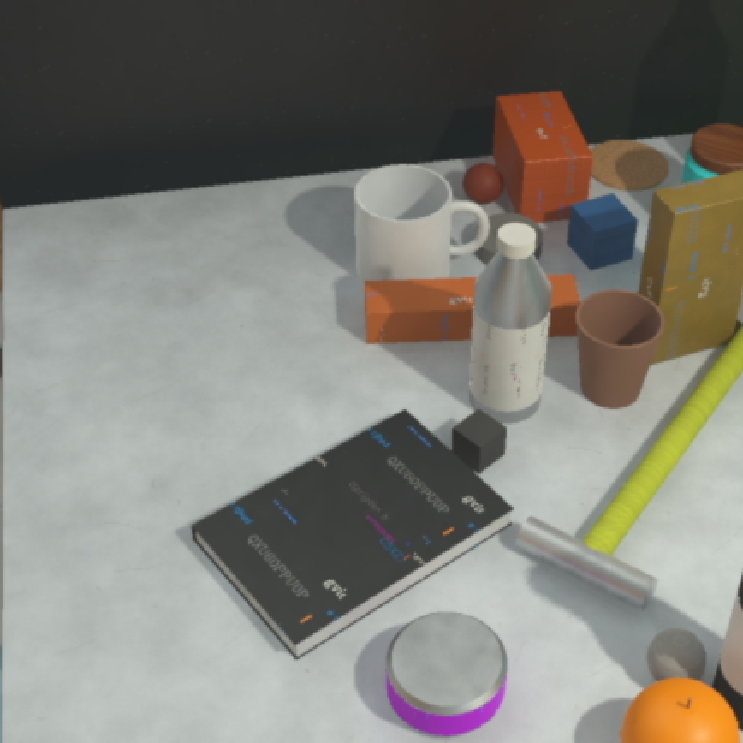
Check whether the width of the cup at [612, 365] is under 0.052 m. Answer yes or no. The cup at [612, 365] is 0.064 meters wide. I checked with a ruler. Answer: no
